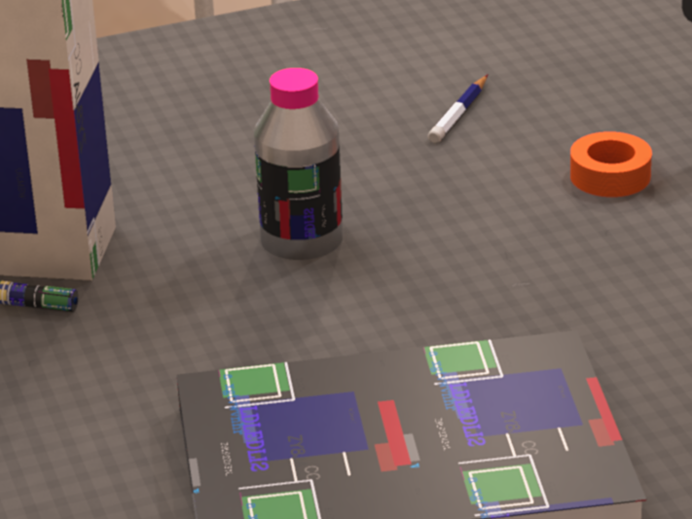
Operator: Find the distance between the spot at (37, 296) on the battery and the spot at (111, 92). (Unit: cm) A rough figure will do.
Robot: Around 29 cm.
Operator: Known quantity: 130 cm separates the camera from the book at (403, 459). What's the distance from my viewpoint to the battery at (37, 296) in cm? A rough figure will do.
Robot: Around 148 cm.
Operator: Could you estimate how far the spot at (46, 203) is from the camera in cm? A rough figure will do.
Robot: Around 148 cm.
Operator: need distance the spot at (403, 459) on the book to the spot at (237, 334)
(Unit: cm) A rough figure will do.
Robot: Around 20 cm.
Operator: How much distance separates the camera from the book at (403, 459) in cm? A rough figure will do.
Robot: 130 cm.
